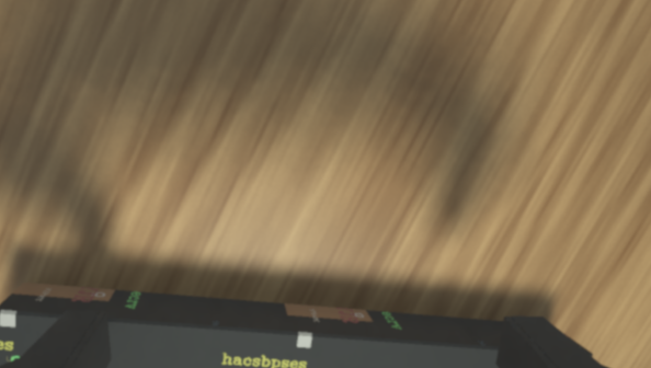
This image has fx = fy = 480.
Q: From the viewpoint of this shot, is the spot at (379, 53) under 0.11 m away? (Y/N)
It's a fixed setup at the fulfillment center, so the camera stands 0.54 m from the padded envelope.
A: N
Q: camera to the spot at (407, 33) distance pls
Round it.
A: It's roughly 0.16 m from the lens.
